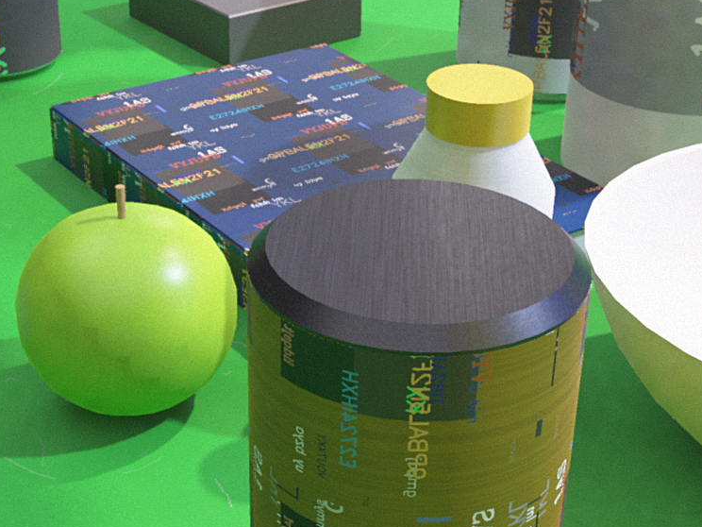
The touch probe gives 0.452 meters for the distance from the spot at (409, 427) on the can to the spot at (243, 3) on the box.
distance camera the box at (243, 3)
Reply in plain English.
0.706 meters.
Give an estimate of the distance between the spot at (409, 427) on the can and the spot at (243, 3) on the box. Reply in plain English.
0.452 meters
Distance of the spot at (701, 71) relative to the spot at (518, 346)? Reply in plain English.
It comes to 0.298 meters.
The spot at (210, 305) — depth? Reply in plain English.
That's 0.421 meters.
